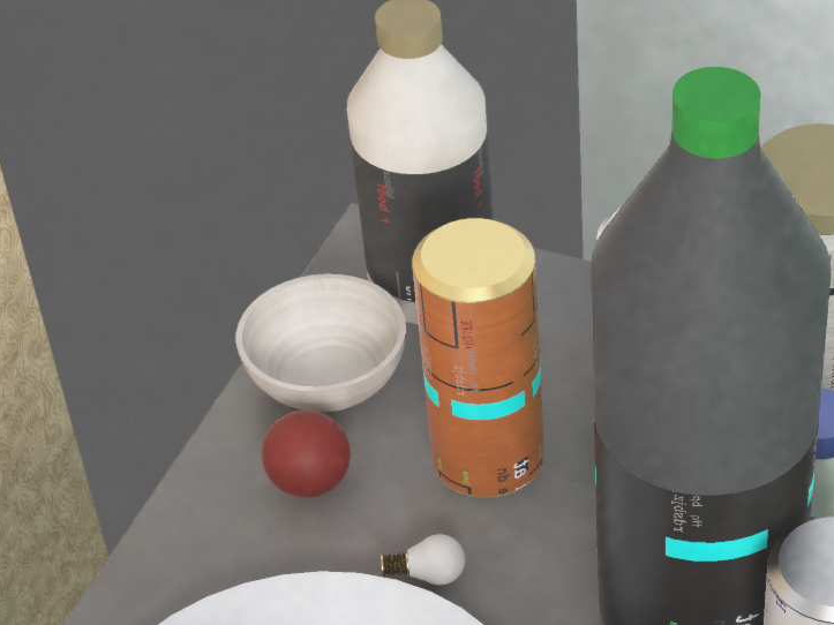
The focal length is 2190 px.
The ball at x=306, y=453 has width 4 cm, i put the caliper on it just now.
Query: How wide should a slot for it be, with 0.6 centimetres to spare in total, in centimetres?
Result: 4.6
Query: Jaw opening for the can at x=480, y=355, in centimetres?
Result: 5.1
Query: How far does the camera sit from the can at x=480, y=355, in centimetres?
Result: 95.7
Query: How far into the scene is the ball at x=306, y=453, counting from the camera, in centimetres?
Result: 99.8
